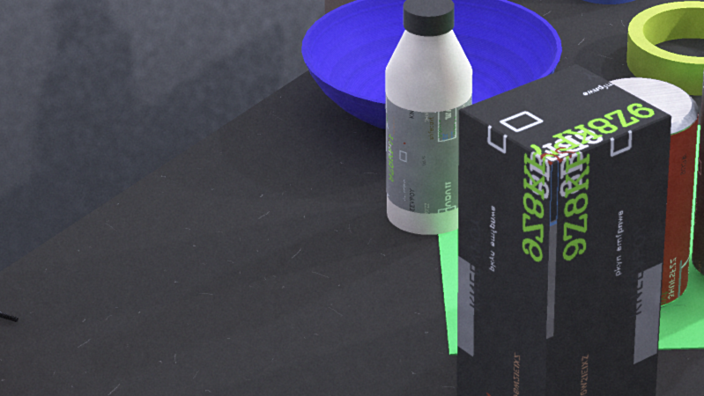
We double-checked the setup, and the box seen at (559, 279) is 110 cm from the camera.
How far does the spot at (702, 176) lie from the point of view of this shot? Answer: 130.9 cm
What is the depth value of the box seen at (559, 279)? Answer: 110 cm
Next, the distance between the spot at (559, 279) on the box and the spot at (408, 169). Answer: 28.1 cm
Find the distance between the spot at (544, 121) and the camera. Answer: 109.7 cm
